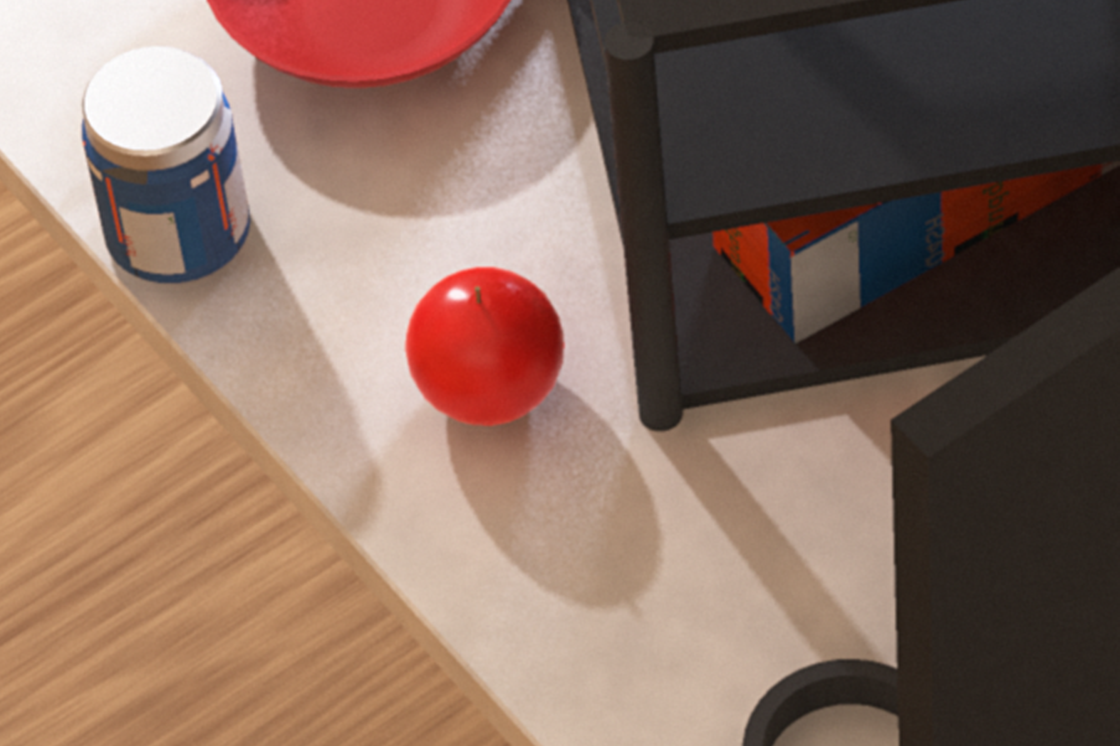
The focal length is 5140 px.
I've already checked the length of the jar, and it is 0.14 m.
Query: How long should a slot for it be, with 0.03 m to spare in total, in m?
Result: 0.17 m
